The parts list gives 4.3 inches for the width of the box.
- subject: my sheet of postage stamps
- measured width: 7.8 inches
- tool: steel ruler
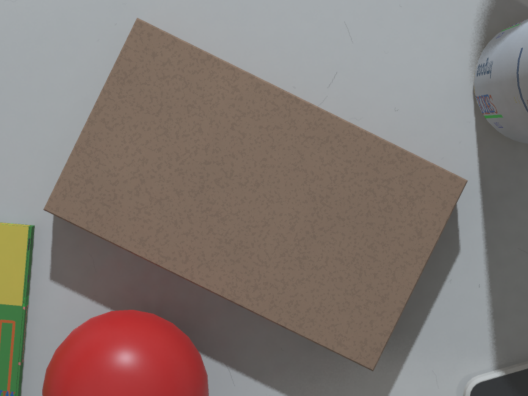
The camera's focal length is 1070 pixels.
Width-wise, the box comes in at 4.3 inches.
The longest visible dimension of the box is 7.4 inches.
